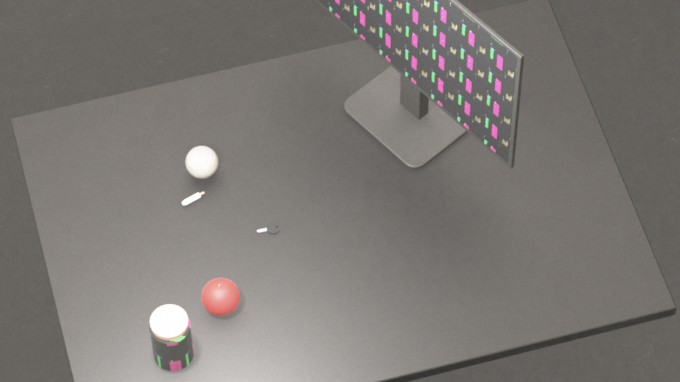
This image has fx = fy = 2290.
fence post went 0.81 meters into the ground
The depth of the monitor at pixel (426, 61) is 4.34 meters.
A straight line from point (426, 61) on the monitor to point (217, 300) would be 0.6 meters long.
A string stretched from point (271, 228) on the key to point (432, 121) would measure 0.4 meters.
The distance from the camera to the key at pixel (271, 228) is 4.42 meters.
